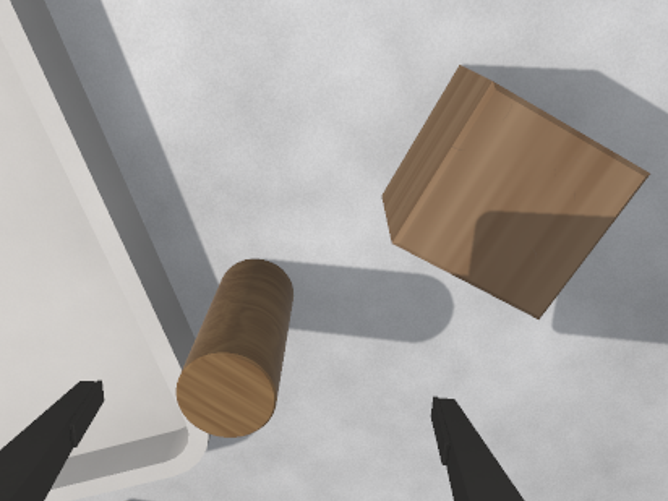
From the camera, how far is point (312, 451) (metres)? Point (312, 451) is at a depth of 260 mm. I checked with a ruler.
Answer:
0.26 m
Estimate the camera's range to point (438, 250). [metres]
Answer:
0.173 m
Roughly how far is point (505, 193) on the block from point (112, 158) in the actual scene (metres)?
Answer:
0.132 m
